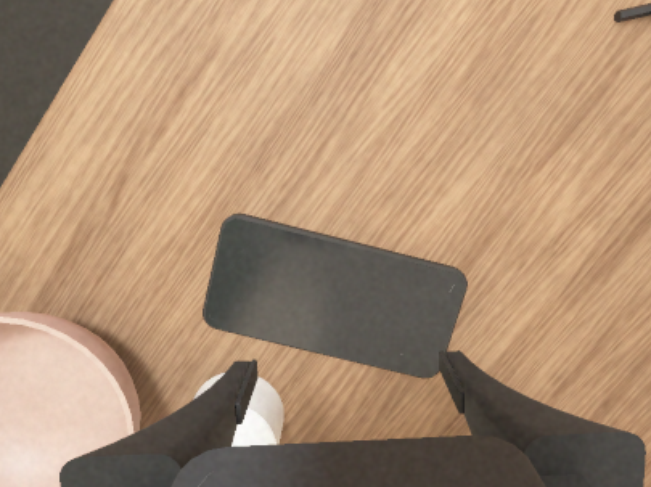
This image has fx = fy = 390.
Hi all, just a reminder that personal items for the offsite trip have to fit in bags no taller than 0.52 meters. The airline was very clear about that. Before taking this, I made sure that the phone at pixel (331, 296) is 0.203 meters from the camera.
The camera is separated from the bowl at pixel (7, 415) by 0.23 meters.
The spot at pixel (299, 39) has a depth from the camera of 0.177 meters.
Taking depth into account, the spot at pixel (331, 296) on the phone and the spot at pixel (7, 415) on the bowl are 0.188 meters apart.
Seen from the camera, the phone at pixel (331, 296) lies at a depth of 0.203 meters.
